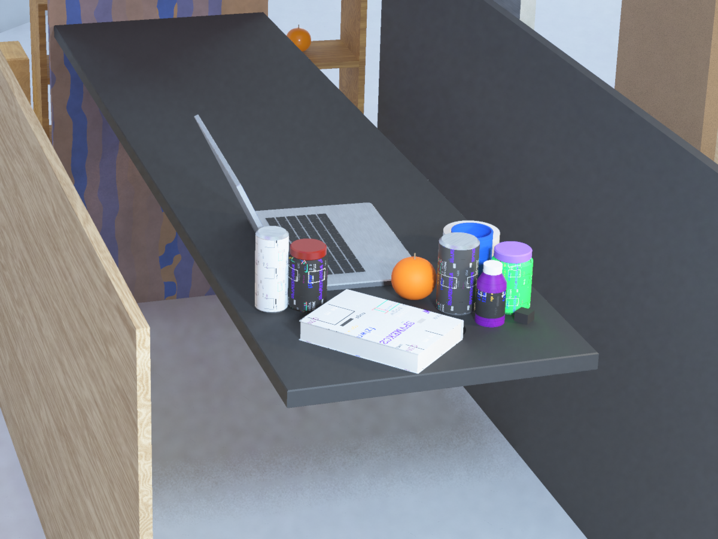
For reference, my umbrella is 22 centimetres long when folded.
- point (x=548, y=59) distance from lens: 395 centimetres.
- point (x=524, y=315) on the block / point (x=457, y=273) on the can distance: 13 centimetres.
